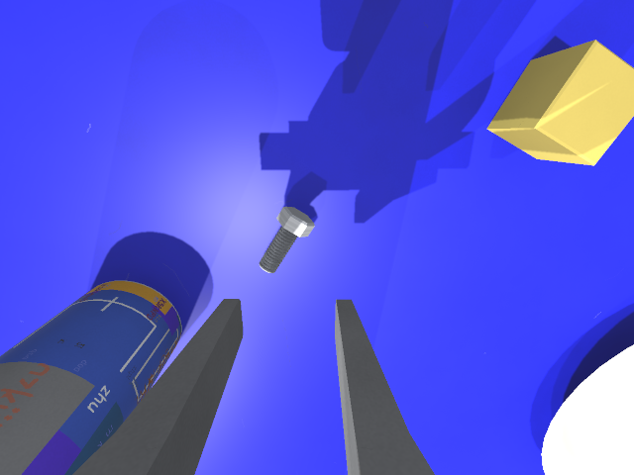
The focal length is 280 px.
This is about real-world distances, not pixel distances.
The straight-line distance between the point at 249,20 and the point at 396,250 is 15cm.
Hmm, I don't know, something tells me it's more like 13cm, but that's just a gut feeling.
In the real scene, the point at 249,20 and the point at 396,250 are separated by 15cm, point to point.
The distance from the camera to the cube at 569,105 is 12cm.
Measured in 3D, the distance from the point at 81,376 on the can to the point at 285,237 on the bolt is 11cm.
